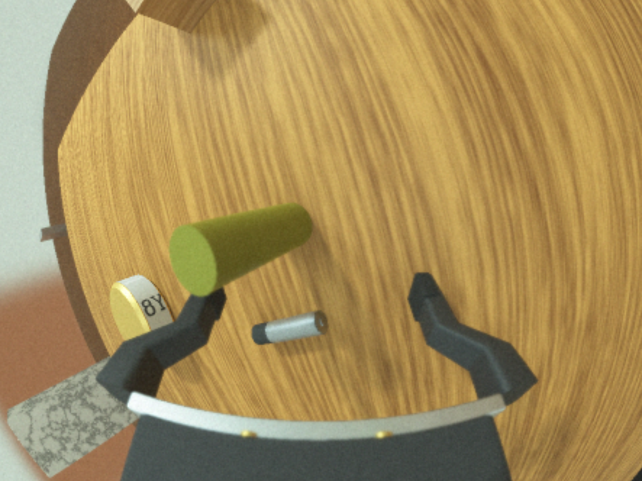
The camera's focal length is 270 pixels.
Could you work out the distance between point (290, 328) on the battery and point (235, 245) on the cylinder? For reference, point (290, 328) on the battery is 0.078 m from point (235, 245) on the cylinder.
0.078 m

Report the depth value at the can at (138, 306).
0.187 m

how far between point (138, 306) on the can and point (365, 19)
0.264 m

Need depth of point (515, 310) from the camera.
0.108 m

